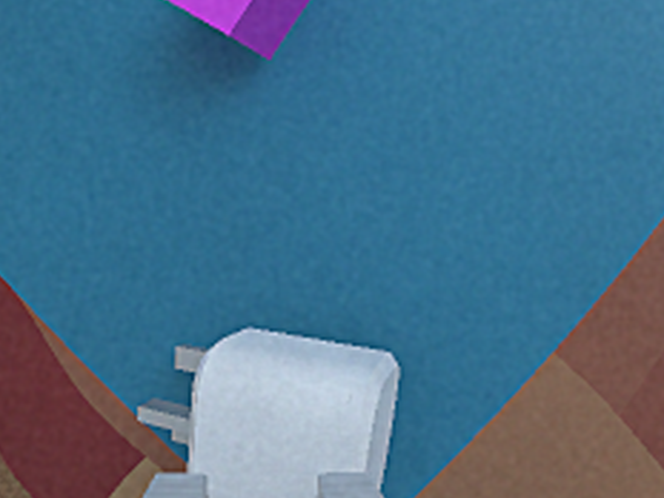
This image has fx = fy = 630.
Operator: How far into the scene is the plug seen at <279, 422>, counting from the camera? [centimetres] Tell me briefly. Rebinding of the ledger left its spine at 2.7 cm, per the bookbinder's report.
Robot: It's roughly 13.2 cm from the lens.
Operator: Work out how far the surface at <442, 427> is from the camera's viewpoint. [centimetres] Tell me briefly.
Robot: About 16.2 cm.
